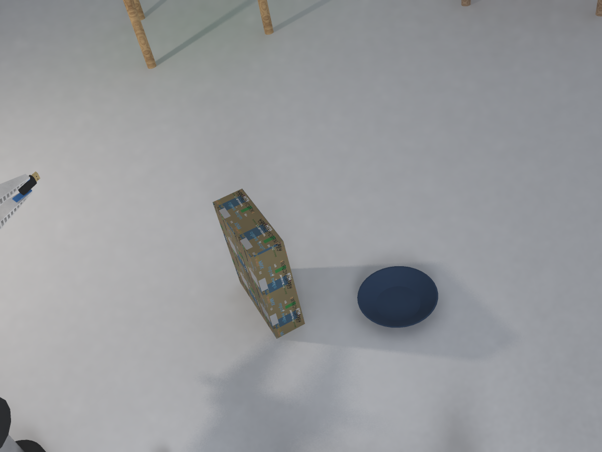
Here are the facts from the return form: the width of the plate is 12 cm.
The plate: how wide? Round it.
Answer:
12 cm
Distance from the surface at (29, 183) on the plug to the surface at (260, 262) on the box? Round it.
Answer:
34 cm
